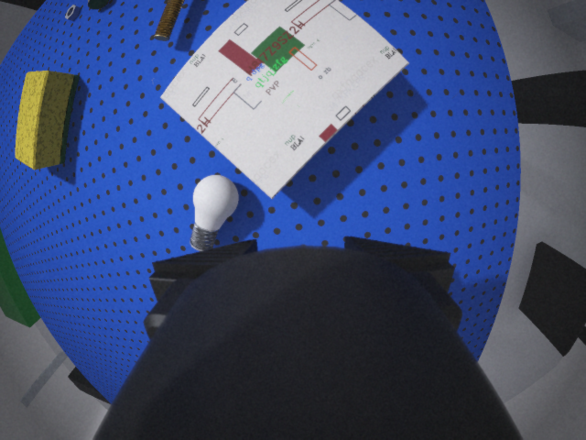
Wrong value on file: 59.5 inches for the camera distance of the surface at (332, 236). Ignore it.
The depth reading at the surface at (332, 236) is 6.2 inches.
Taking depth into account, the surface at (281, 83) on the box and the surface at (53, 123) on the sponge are 8 inches apart.
